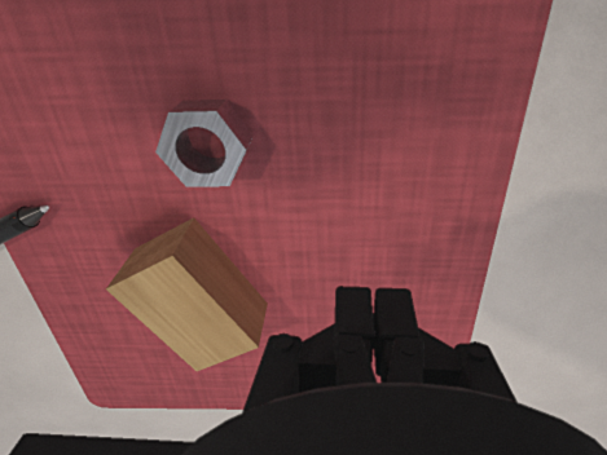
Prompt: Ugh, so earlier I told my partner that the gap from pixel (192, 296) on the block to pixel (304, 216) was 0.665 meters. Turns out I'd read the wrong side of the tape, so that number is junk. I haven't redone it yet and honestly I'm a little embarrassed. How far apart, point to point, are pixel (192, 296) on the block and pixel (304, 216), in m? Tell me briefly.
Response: Looks like 0.064 meters.

